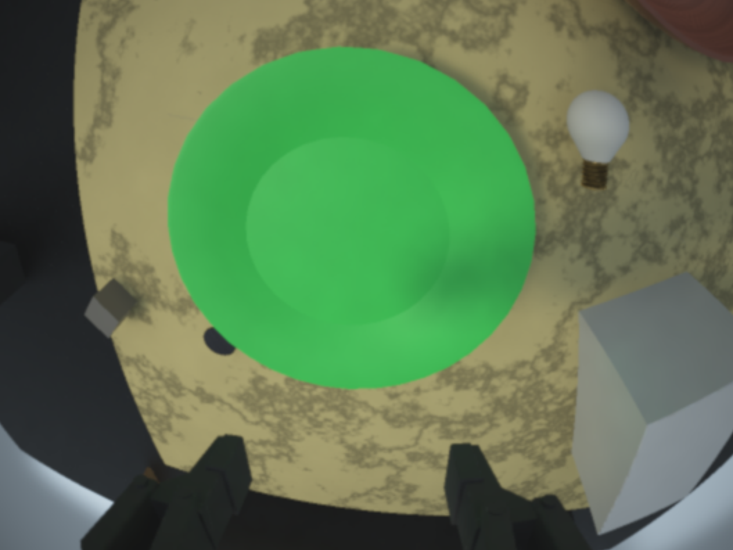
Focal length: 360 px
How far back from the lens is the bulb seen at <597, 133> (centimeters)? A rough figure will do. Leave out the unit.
12
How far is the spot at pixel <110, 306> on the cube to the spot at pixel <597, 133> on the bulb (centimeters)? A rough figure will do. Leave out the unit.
29
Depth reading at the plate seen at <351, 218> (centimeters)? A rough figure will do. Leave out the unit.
18
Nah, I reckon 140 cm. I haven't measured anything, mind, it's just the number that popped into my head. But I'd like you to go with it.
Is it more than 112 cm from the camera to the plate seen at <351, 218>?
No.
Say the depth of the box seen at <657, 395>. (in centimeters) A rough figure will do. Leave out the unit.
13
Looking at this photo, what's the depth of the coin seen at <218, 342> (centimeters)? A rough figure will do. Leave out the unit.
23
